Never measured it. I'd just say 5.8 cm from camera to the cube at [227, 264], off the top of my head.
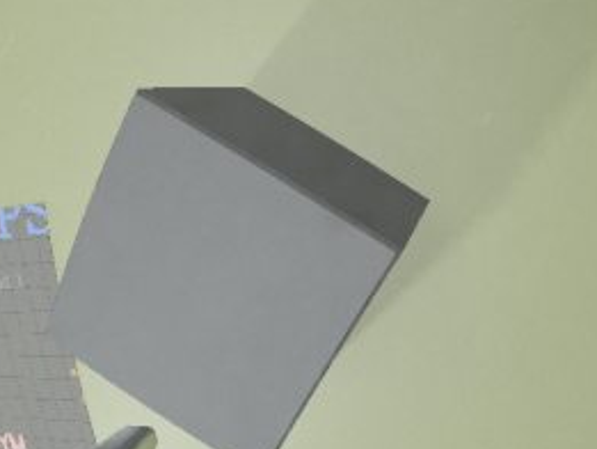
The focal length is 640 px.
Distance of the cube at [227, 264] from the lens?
approximately 12.6 cm
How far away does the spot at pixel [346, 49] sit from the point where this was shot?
approximately 17.2 cm
